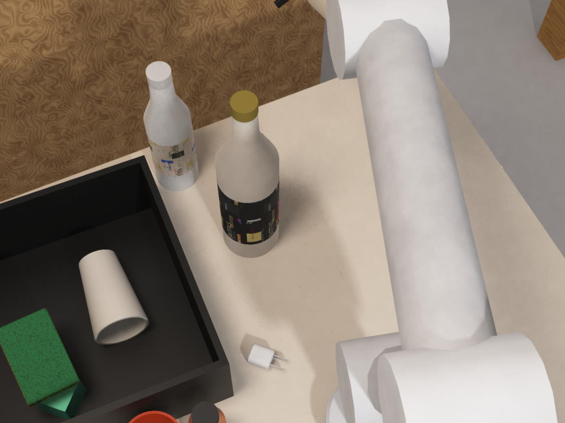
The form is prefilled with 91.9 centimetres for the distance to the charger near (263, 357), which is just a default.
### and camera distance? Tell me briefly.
107.5 centimetres, roughly.

